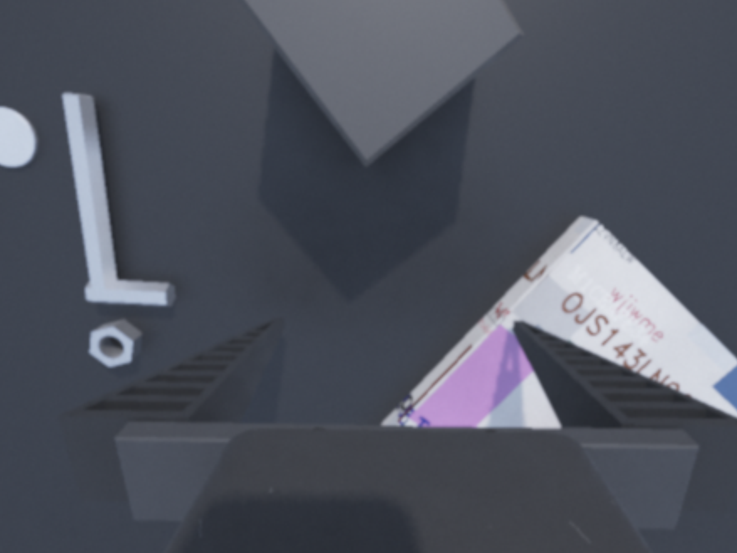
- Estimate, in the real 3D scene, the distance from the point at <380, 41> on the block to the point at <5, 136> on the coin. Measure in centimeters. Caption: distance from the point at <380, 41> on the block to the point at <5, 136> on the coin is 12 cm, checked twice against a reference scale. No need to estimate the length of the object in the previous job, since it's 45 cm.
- 12 cm
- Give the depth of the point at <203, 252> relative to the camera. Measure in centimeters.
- 14 cm
